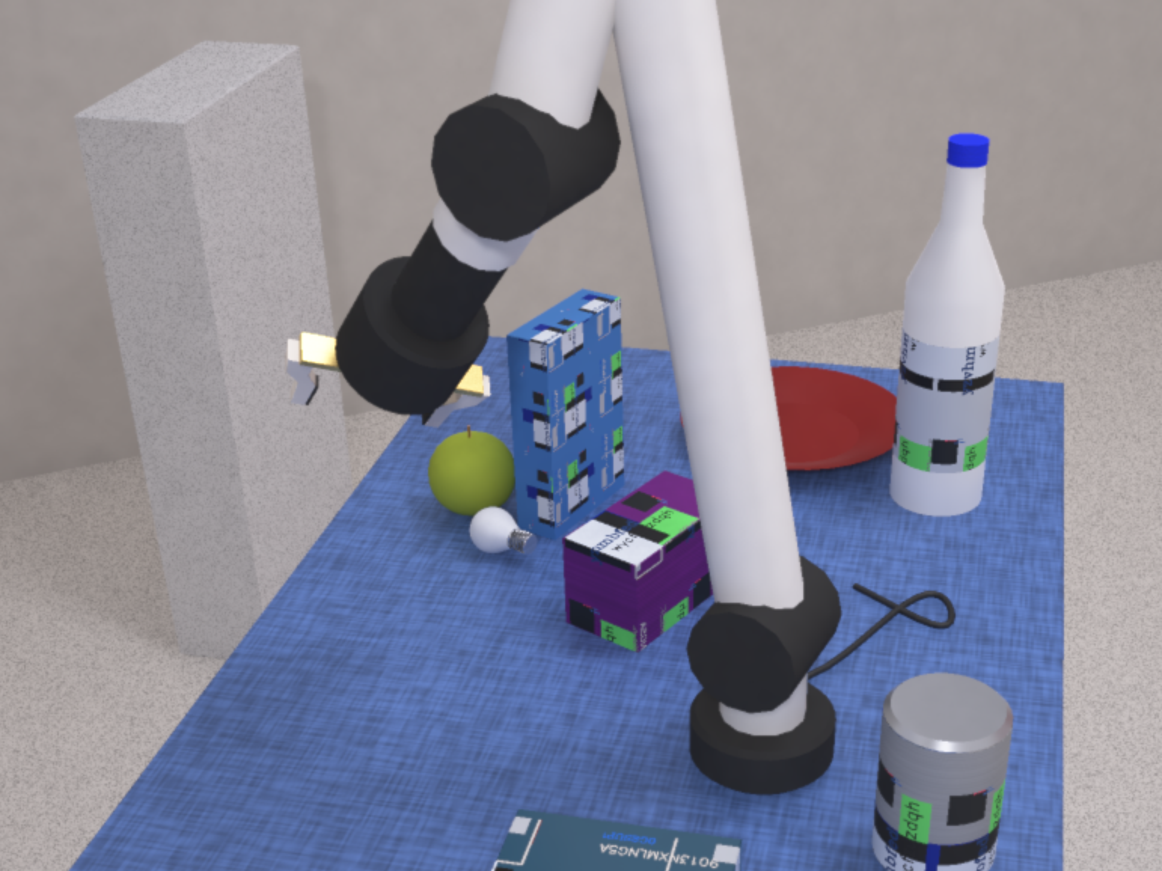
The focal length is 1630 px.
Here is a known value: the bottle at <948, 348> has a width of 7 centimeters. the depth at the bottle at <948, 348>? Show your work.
Physical span: about 7.0 cm (given)
Endpoints: (903, 319), (999, 329)
Apparent span = sqrt((999 - 903)^2 + (329 - 319)^2) = 97 px
Distance from the camera = focal length * physical span / apparent span = 1630 * 7.0 / 97 = 117.6 cm
